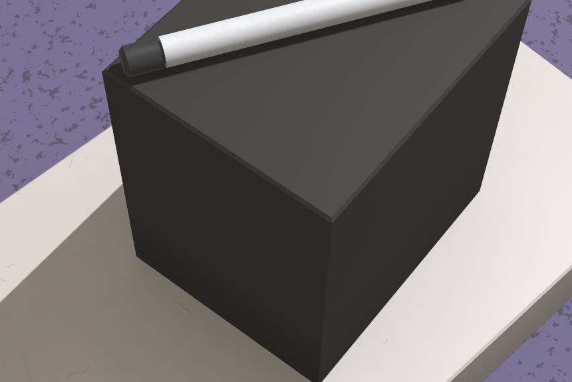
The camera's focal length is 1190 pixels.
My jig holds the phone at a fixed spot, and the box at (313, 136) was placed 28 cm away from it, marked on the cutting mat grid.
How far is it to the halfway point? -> 14 cm
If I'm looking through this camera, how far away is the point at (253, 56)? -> about 29.3 cm
